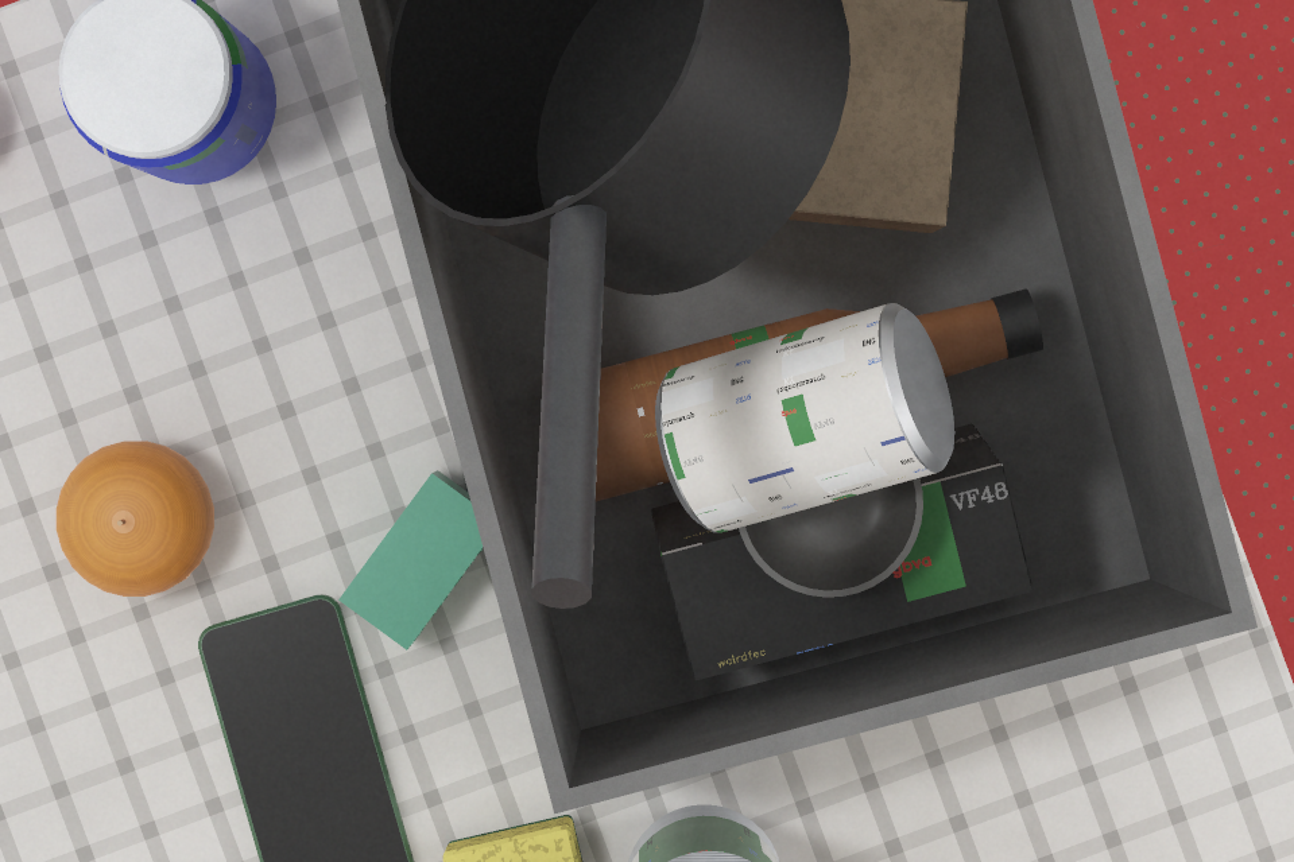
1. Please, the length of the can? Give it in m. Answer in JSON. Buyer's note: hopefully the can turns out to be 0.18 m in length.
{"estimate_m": 0.13}
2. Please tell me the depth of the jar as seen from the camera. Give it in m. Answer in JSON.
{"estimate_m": 1.38}
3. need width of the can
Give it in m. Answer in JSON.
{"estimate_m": 0.07}
